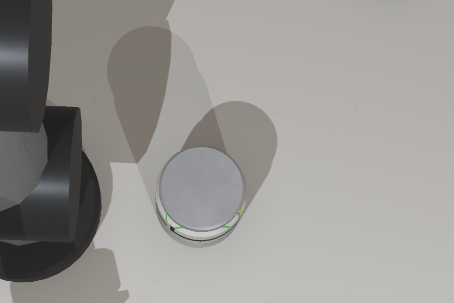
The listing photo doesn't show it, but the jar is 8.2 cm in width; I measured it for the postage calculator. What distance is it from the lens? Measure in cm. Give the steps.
True size ≈ 8.2 cm (as stated)
Endpoints: (155, 196), (246, 196)
Size in the image = 246 - 155 = 91 px
Focal length ≈ 1140 px
Depth = focal length · true size / size in the image = 1140 · 8.2 / 91 = 102.7 cm
